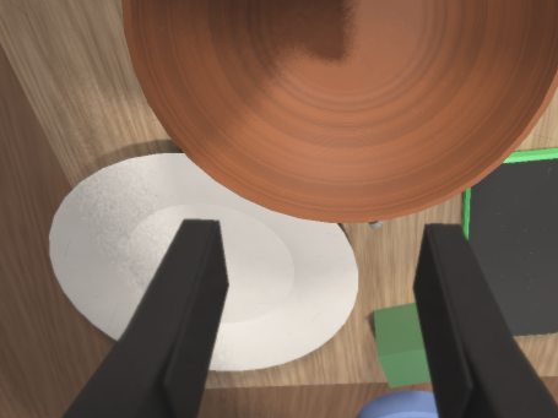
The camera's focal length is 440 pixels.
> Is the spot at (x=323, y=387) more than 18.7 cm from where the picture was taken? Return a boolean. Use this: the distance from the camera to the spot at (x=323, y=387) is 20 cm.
true
